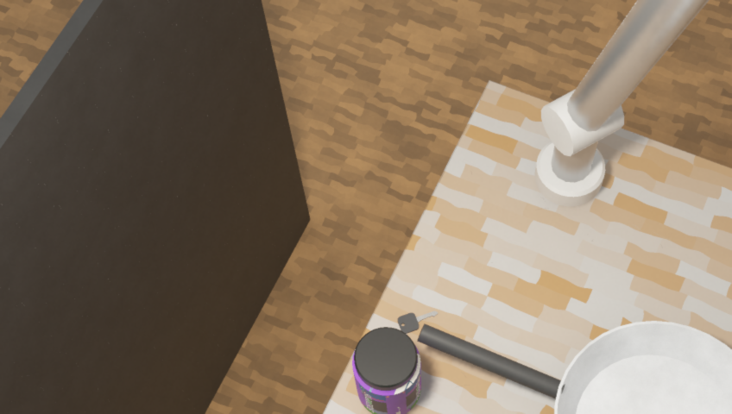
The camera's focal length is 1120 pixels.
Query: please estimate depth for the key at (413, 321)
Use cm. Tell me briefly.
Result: About 135 centimetres from the camera.
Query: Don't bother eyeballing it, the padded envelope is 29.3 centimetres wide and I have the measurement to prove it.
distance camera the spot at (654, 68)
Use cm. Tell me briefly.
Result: 237.4 centimetres, roughly.
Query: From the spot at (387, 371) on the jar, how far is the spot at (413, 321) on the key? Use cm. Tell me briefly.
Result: About 15.2 centimetres apart.
